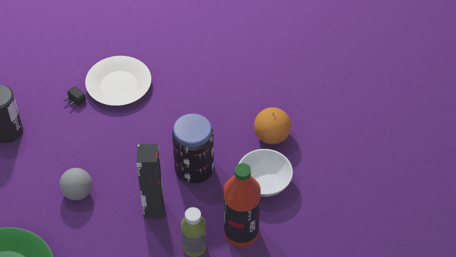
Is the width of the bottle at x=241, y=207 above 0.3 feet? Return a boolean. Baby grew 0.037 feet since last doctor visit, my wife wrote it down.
False
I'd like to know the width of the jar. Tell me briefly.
0.3 feet or so.
